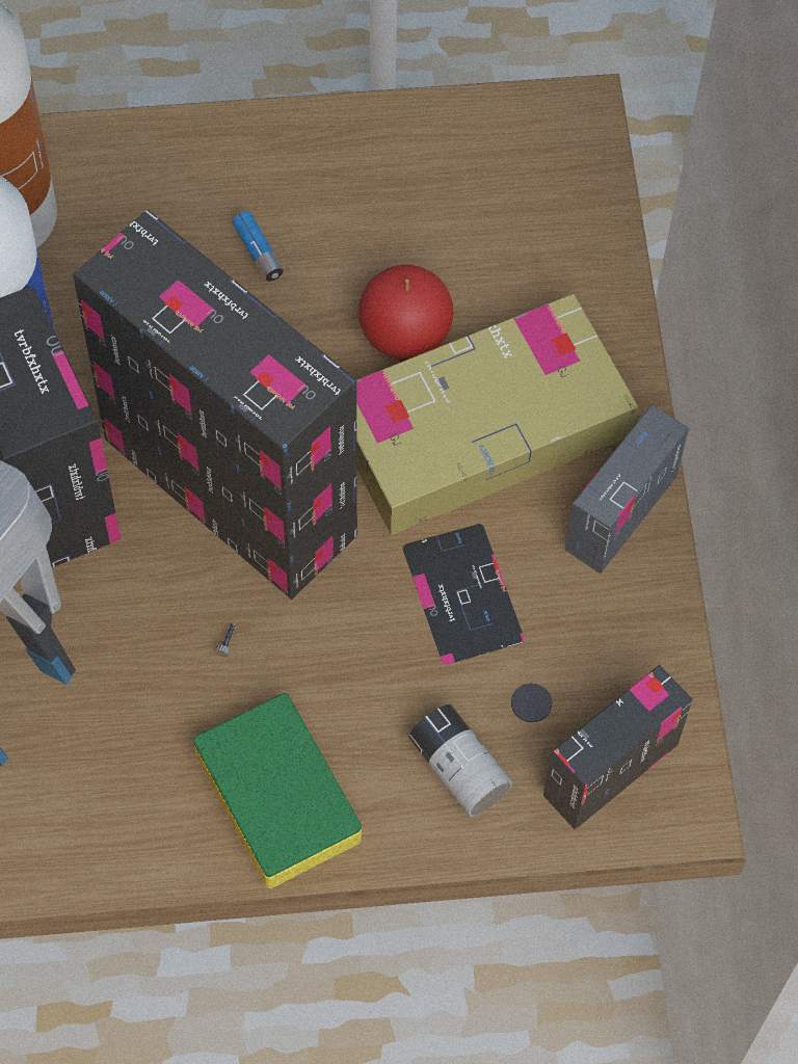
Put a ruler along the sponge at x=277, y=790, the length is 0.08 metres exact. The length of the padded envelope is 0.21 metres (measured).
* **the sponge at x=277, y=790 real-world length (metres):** 0.08
